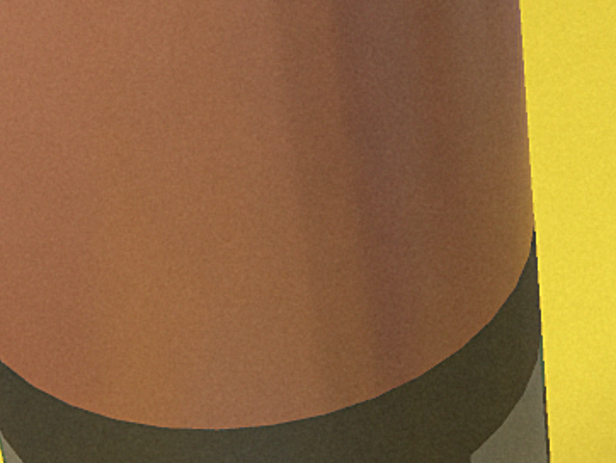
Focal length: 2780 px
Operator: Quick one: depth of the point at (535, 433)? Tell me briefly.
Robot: 433 millimeters.
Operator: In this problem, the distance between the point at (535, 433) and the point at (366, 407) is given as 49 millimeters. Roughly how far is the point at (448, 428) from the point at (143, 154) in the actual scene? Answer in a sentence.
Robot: It comes to 74 millimeters.
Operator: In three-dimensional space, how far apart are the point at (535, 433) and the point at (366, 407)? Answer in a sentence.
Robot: I get 49 millimeters.
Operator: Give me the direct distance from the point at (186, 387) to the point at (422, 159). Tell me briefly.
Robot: 48 millimeters
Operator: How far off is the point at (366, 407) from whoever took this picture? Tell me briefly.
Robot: 405 millimeters.
